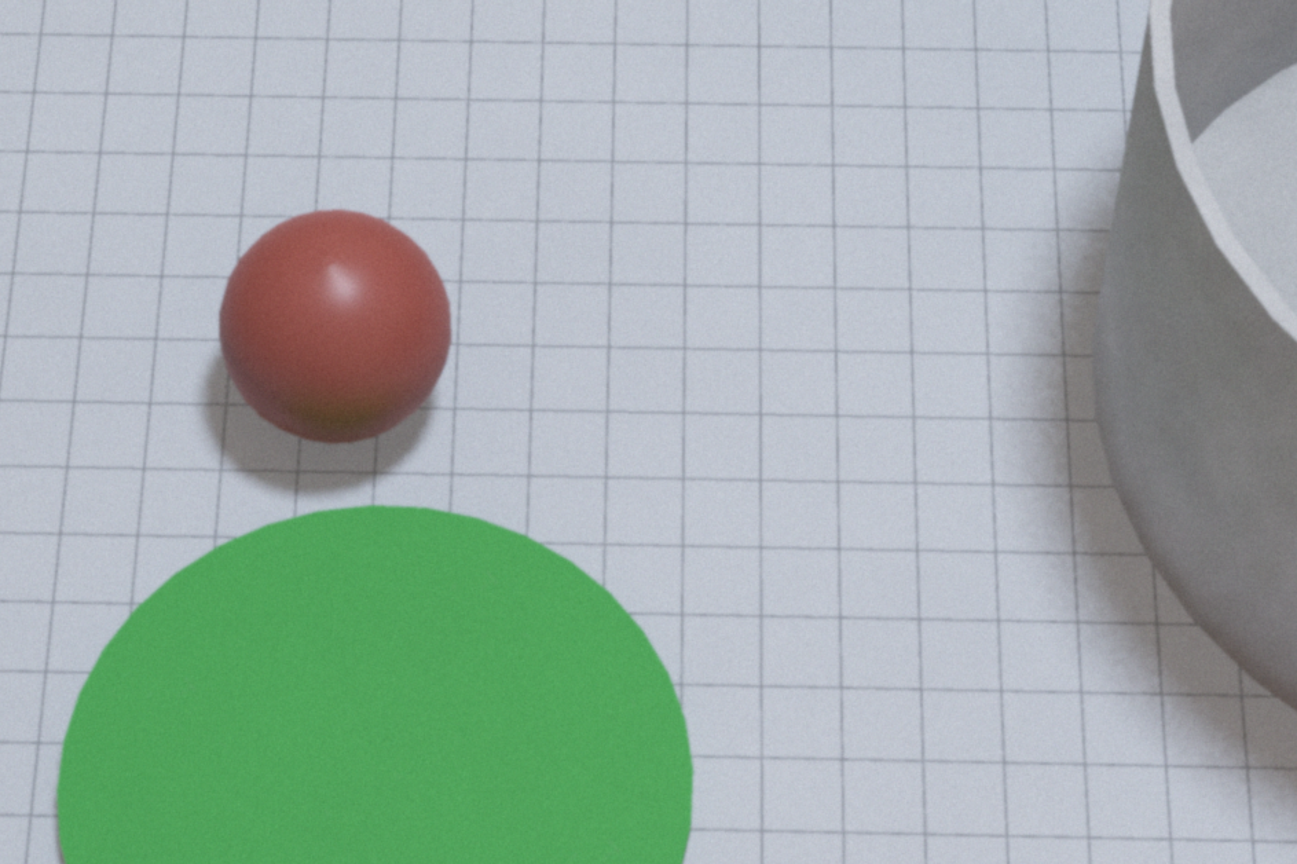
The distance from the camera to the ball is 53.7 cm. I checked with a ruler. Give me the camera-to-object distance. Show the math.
Distance from the camera = 53.7 cm (given)
No estimate is needed, so the answer is 53.7 cm.
